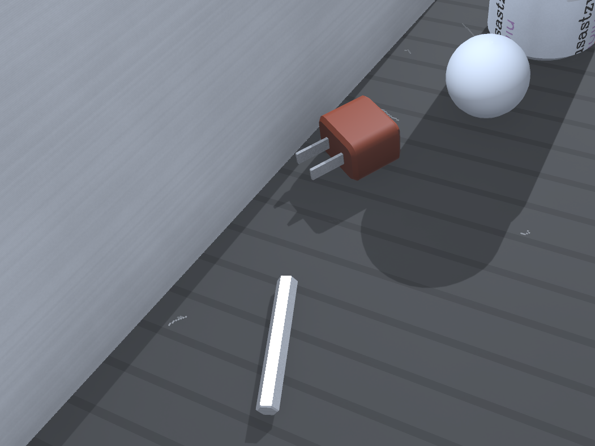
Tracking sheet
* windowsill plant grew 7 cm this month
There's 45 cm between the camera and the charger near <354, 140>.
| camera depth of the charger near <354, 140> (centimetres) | 45 |
